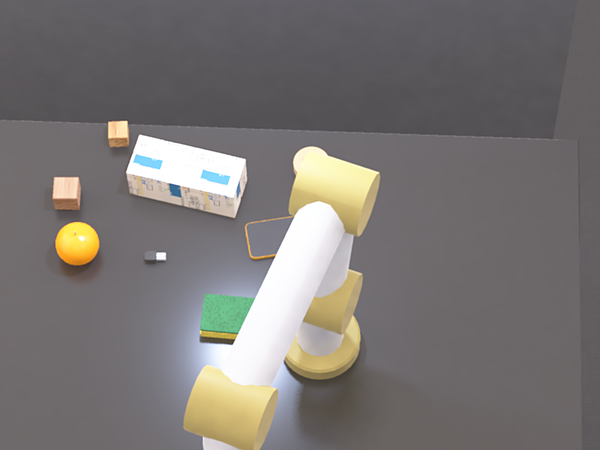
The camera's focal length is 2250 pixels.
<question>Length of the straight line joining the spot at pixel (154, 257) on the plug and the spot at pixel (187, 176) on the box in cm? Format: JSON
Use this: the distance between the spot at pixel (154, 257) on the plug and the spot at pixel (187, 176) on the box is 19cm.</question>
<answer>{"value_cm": 19}</answer>
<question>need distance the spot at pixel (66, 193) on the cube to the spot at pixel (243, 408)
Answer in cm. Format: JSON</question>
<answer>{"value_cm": 94}</answer>
